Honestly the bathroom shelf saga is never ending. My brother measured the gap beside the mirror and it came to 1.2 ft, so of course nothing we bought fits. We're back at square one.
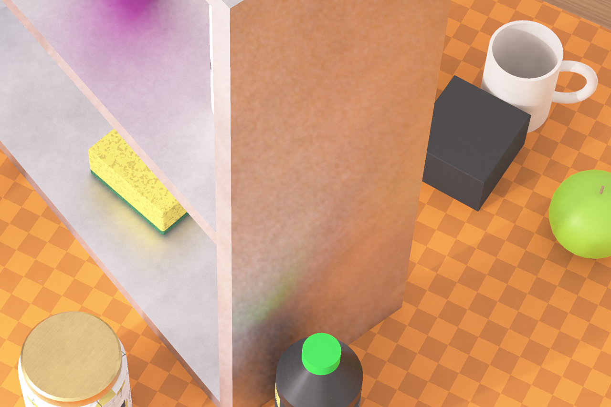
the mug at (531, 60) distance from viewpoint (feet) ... 5.7
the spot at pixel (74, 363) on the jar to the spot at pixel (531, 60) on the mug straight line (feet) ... 1.8
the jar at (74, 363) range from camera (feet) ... 4.8
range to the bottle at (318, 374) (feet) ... 4.8
